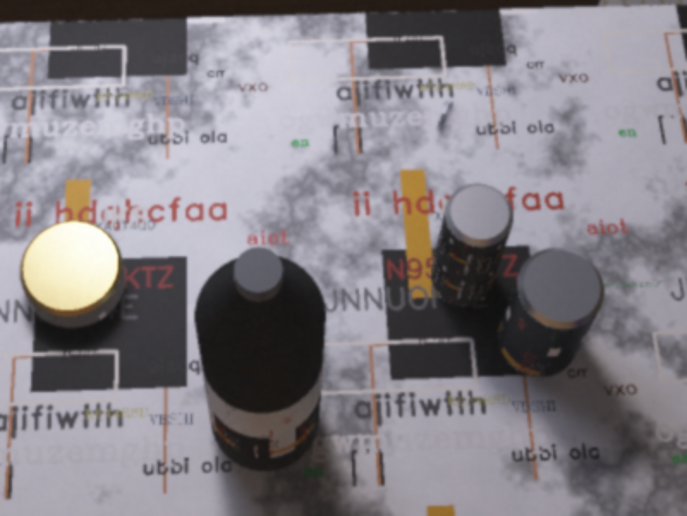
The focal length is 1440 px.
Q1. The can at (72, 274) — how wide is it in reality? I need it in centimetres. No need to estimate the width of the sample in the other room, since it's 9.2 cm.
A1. about 8.2 cm

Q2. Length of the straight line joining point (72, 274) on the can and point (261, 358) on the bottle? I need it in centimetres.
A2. about 30.3 cm

